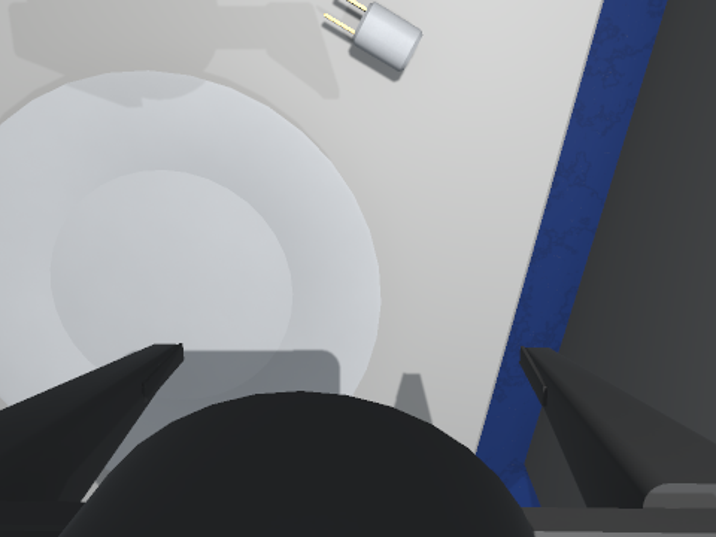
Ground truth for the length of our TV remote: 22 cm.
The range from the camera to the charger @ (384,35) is 30.1 cm.
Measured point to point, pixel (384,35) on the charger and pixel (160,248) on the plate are 17.9 cm apart.
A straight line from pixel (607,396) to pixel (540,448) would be 103.8 cm long.
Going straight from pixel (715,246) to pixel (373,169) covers 51.1 cm.
